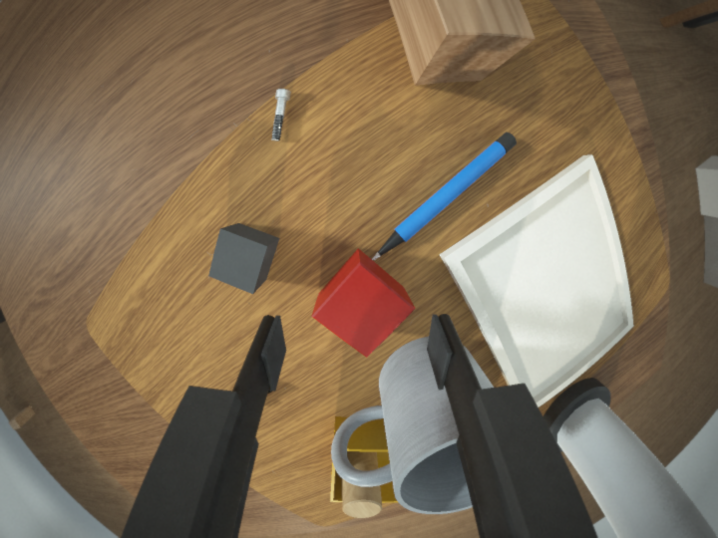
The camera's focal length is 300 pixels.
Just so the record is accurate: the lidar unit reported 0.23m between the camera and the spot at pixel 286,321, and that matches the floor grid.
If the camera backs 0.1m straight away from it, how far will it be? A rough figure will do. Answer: 0.33m
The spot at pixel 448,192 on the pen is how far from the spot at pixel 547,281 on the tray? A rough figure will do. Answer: 0.12m
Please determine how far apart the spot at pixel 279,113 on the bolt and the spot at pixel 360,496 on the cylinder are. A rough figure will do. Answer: 0.3m
